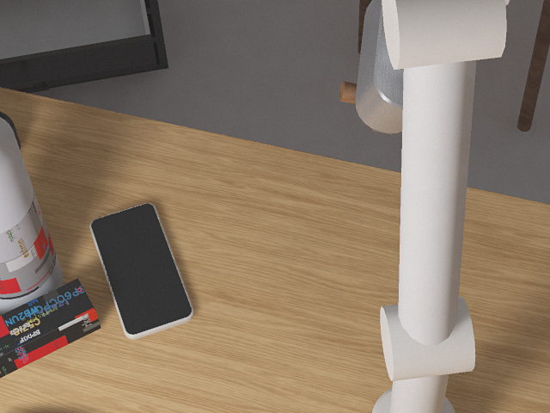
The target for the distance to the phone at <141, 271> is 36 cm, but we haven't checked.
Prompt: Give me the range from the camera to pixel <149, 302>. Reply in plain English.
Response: The camera is 123.5 cm from pixel <149, 302>.

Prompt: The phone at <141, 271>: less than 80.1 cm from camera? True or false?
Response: False.

